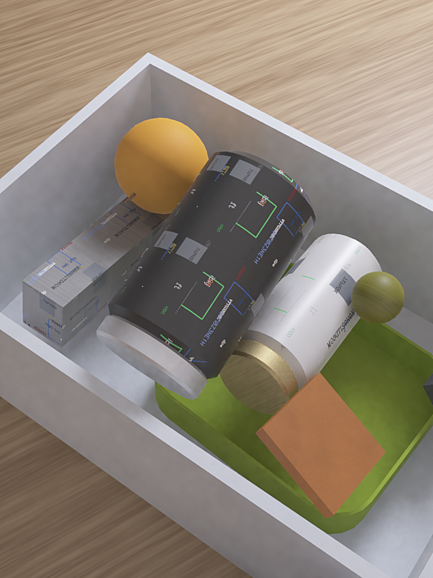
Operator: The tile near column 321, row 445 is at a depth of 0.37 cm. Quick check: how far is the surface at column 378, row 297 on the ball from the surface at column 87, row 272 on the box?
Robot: They're about 20.1 cm apart.
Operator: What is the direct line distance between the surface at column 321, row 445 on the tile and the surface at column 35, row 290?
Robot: approx 21.8 cm
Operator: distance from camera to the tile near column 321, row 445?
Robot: I think there's been a mix-up: it looks like 53.7 cm, not 0.37 cm.
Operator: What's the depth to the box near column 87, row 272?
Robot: Depth: 60.7 cm.
